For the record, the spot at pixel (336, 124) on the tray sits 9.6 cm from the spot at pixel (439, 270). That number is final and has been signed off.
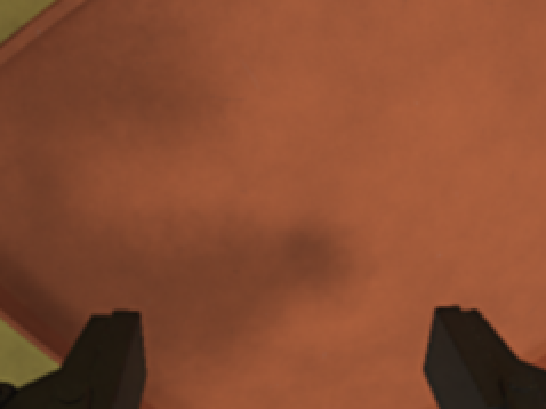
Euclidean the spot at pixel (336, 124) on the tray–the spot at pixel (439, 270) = 9.6 cm
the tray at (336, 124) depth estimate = 19.8 cm
